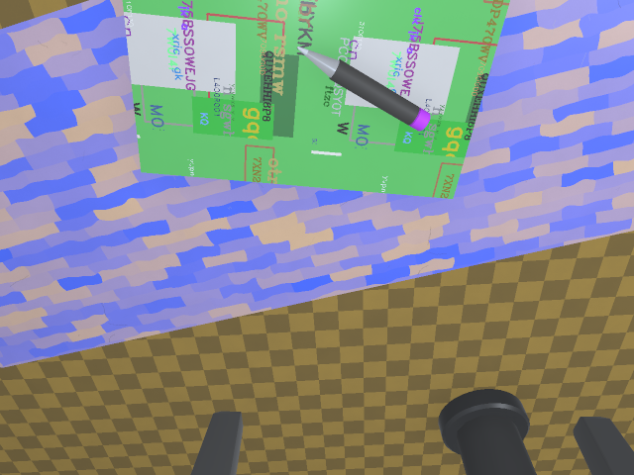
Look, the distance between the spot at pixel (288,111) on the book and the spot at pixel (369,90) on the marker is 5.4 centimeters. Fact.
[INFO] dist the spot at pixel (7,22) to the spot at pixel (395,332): 37.2 centimeters
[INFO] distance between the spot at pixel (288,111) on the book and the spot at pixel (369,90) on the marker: 5.4 centimeters
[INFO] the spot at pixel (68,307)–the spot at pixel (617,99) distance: 45.9 centimeters
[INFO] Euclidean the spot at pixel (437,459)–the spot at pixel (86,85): 51.5 centimeters
